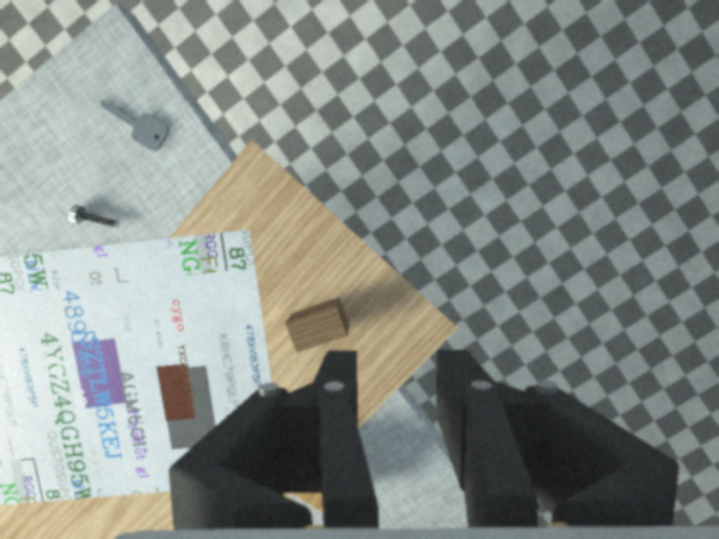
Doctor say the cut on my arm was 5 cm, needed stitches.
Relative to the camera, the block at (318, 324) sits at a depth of 35 cm.
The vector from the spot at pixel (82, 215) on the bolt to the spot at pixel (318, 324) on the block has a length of 20 cm.
